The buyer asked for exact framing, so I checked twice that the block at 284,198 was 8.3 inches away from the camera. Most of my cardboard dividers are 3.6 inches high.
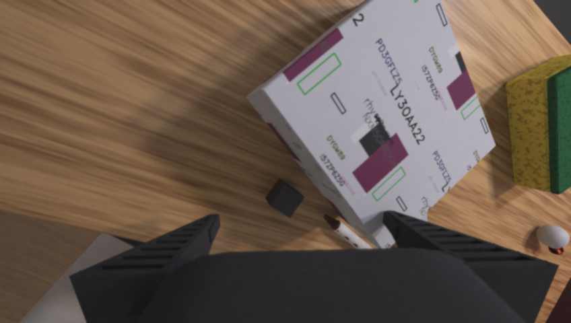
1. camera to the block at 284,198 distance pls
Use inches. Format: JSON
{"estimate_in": 8.3}
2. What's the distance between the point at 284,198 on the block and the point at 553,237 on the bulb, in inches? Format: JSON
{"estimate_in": 17.3}
